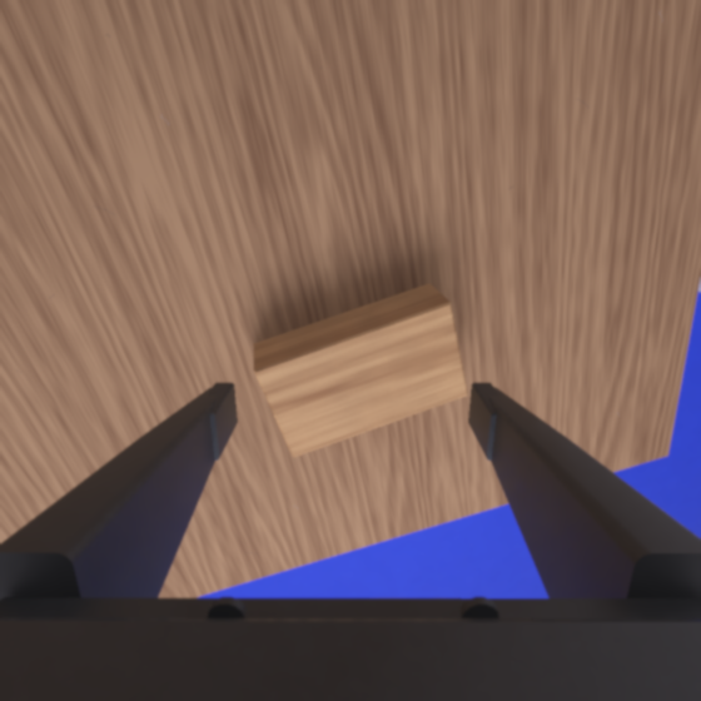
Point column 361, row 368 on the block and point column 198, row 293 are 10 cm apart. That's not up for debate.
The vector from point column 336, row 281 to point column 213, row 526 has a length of 20 cm.
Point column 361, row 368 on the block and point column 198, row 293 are 10 cm apart.
